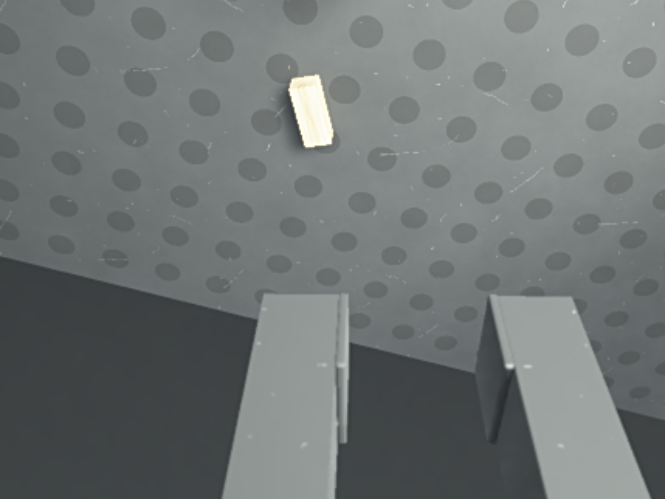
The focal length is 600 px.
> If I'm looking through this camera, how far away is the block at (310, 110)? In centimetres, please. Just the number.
51.3
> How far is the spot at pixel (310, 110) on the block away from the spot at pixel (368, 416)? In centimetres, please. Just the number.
212.3
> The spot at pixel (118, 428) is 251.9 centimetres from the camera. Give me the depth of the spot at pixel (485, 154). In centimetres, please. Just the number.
52.7
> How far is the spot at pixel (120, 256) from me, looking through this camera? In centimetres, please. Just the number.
64.4
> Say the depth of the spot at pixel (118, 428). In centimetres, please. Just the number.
251.9
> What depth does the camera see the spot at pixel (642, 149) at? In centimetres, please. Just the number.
51.2
